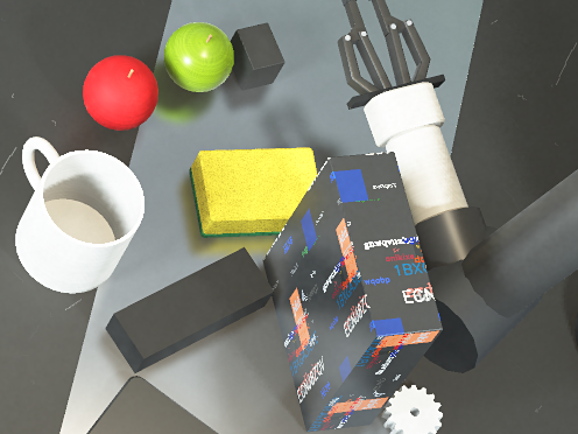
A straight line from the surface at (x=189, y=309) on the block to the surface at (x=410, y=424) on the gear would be 0.2m long.
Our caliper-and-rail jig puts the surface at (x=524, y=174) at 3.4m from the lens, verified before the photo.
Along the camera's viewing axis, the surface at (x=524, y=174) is 3.4m out.
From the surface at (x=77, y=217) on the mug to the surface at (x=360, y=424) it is 0.3m.
